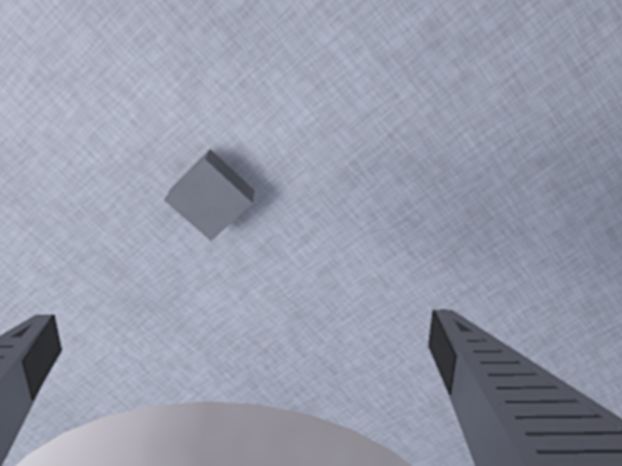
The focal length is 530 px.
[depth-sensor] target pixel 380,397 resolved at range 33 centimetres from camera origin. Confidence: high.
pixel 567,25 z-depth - 24 centimetres.
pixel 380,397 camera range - 33 centimetres.
